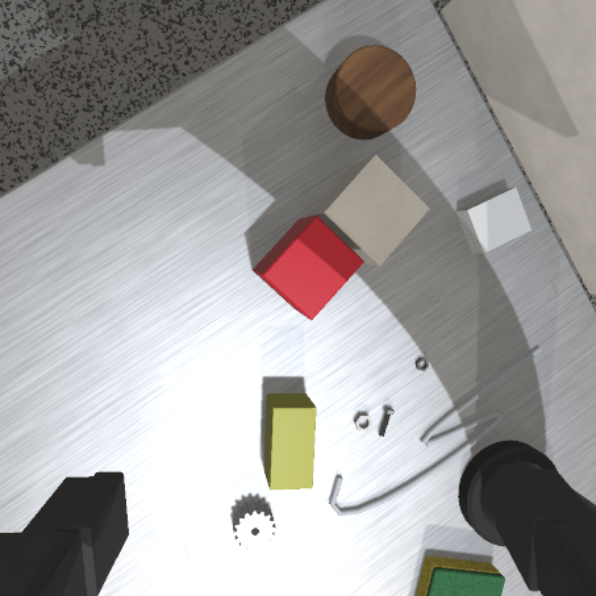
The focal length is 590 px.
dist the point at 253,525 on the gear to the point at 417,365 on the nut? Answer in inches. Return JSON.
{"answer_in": 7.2}
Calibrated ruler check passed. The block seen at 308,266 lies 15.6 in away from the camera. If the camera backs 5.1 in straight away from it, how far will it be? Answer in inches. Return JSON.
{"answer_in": 20.7}
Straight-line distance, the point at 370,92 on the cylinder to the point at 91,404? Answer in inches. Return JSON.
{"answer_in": 12.2}
